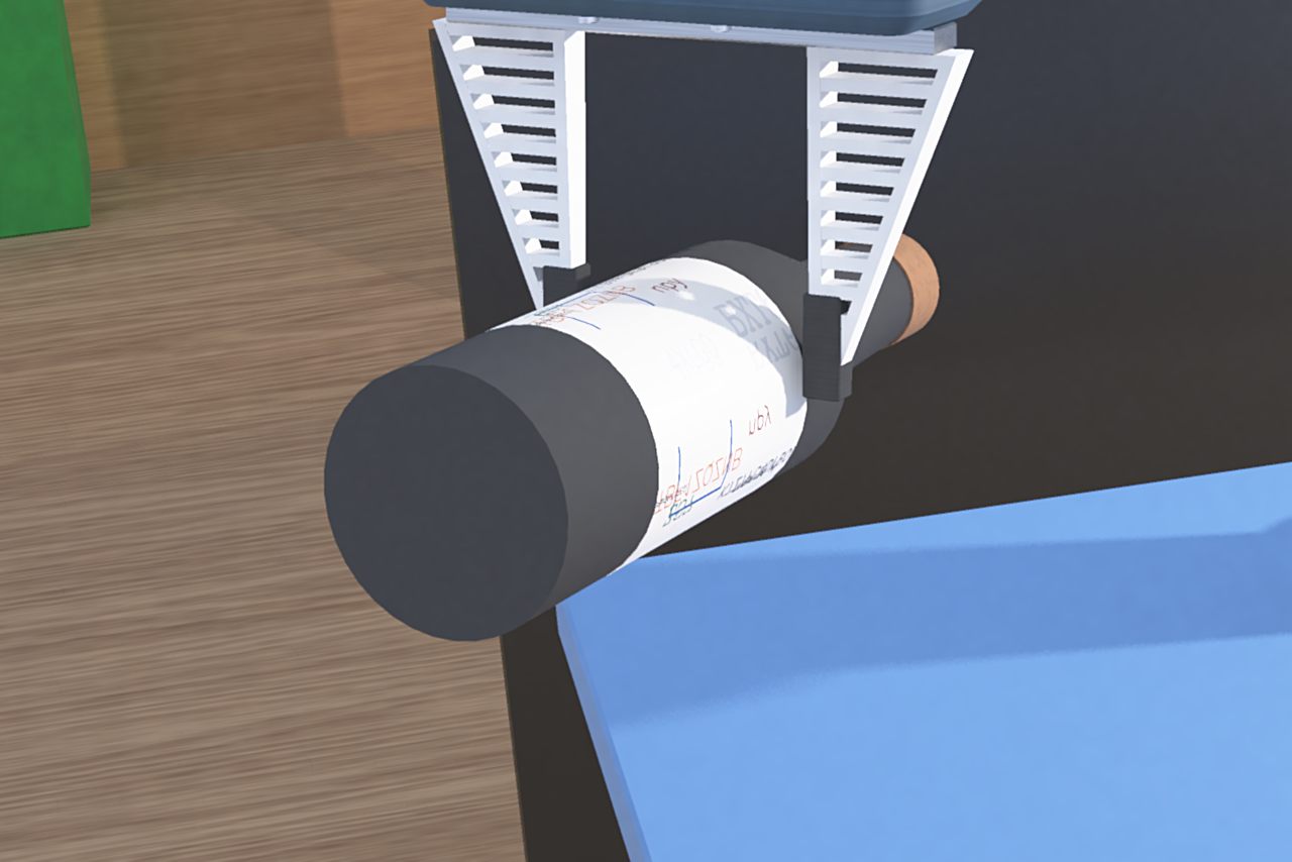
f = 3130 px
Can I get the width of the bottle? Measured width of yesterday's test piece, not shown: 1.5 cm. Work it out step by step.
Distance ≈ 68.5 cm
Edge pixels: (534, 311), (637, 557)
Span in pixels = √((637 - 534)² + (557 - 311)²) = 267 px
Real span = distance × span in pixels / focal length = 68.5 × 267 / 3130 = 5.8 cm
